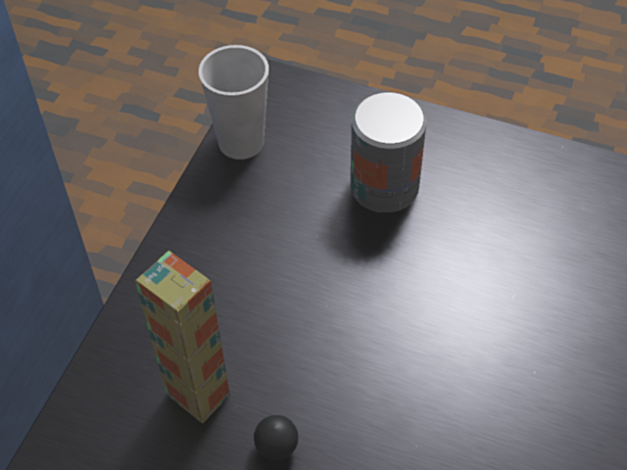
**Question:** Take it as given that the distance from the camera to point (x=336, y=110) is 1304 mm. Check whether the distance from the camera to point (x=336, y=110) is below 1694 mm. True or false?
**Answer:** True.

